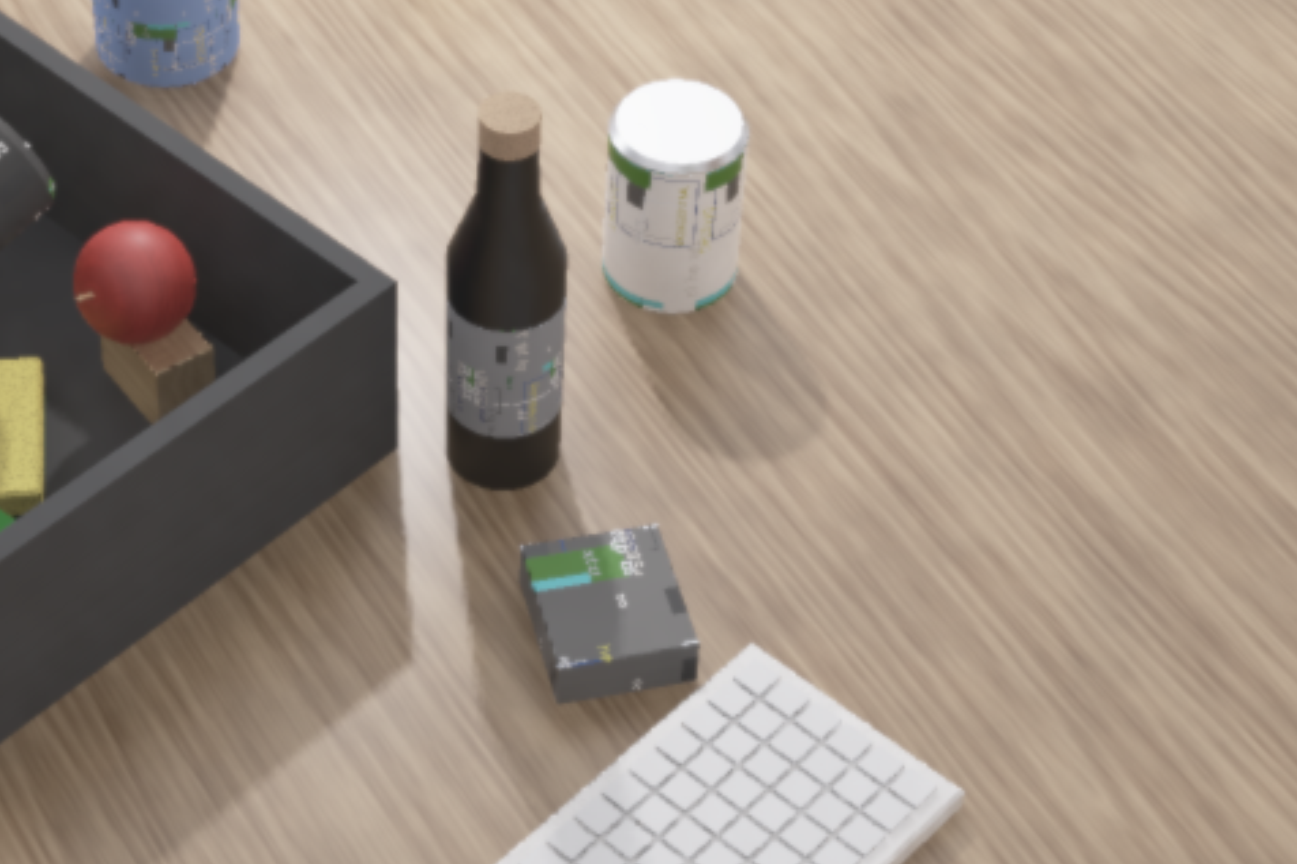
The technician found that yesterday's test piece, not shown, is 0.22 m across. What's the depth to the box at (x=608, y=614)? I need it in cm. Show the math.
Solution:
Physical span ≈ 7.3 cm
Endpoints: (534, 626), (681, 600)
Span in pixels = √((681 - 534)² + (626 - 600)²) = 149 px
Focal length ≈ 3240 px
Distance = focal length × physical span / span in pixels = 3240 × 7.3 / 149 = 158.7 cm
